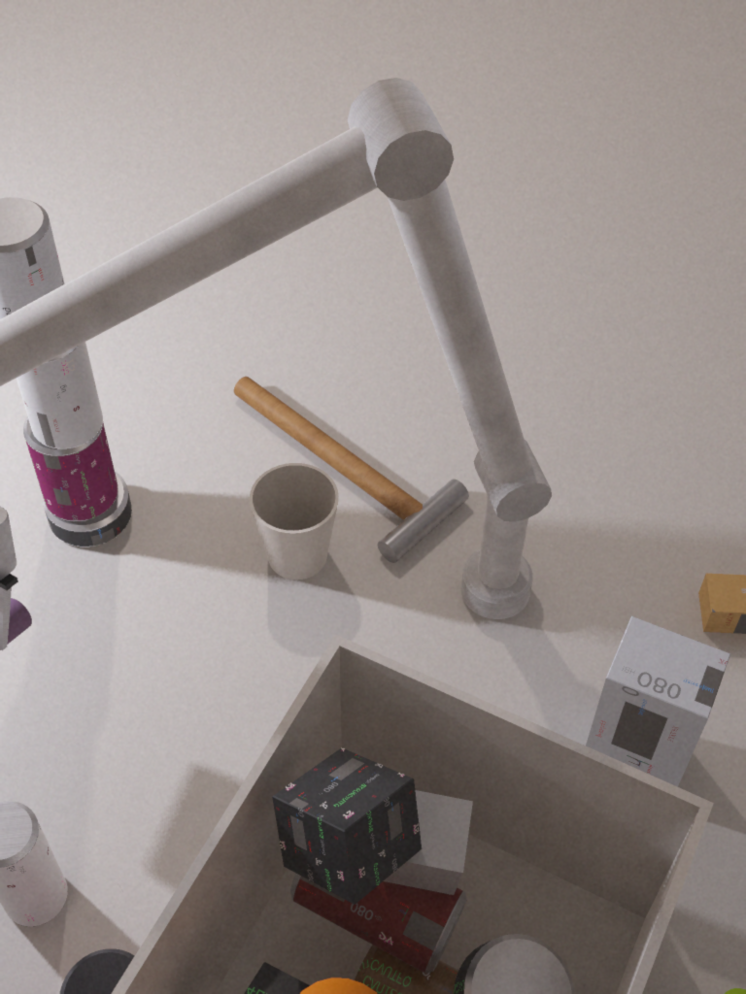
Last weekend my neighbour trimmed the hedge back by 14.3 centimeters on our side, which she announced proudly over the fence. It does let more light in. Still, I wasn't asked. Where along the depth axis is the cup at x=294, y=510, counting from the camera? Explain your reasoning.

Actual size ≈ 11.2 cm
Edge pixels: (282, 464), (318, 571)
Size in the image = √((318 - 282)² + (571 - 464)²) = 113 px
Focal length ≈ 1290 px
Distance from the camera = focal length · actual size / size in the image = 1290 · 11.2 / 113 = 127.9 cm
